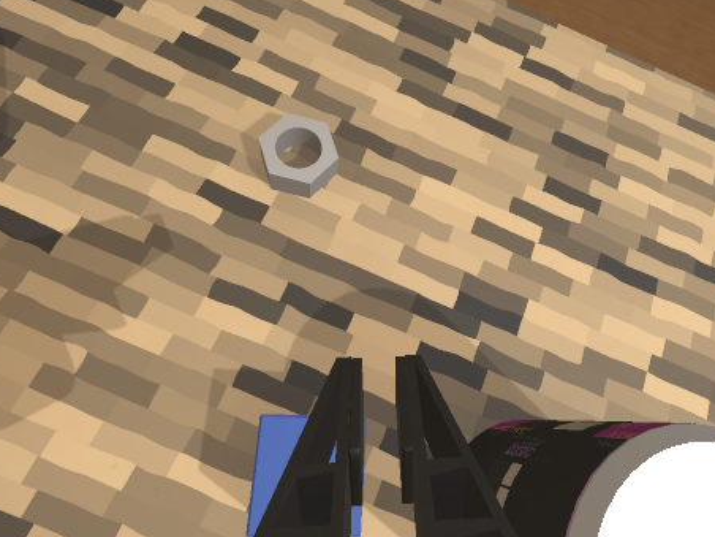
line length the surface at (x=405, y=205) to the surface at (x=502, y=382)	93 mm
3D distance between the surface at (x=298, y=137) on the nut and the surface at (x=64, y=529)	179 mm
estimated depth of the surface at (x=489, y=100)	267 mm
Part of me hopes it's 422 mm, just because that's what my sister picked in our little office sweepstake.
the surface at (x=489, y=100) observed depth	267 mm
